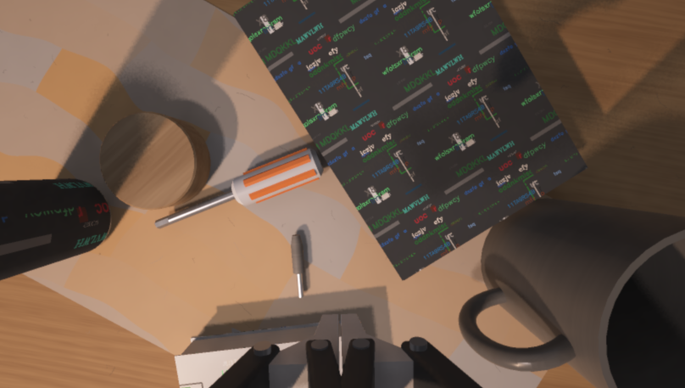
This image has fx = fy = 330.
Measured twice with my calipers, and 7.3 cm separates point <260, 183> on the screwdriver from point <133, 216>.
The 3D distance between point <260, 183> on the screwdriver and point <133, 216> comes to 7.3 cm.
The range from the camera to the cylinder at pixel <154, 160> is 15 cm.
